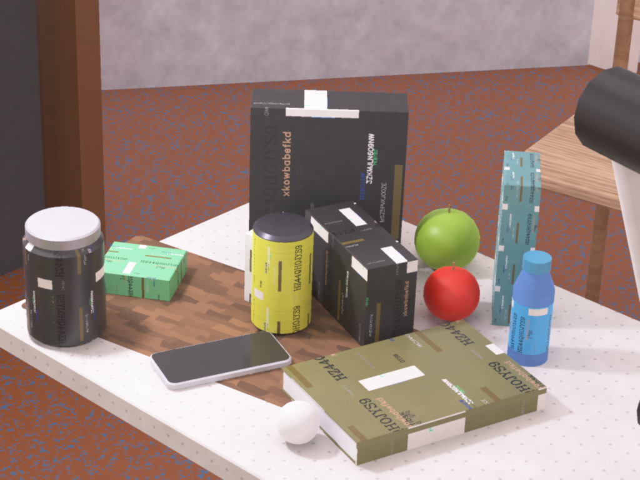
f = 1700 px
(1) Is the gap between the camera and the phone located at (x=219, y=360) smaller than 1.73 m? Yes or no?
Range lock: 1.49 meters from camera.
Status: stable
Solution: Yes.
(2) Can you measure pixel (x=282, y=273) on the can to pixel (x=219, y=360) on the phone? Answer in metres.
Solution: 0.1 m.
